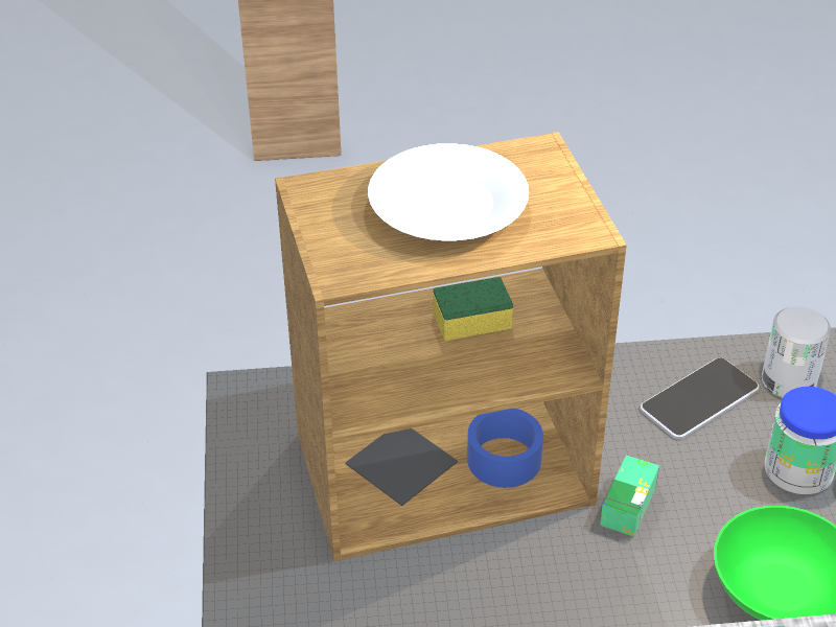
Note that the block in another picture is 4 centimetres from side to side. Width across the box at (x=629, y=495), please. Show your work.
Distance ≈ 176.1 cm
Opposite edges: (610, 486), (648, 503)
Span in pixels = √((648 − 610)² + (503 − 486)²) = 42 px
Focal length ≈ 1440 px
Real span = distance × span in pixels ÷ focal length = 176.1 × 42 ÷ 1440 = 5.1 cm
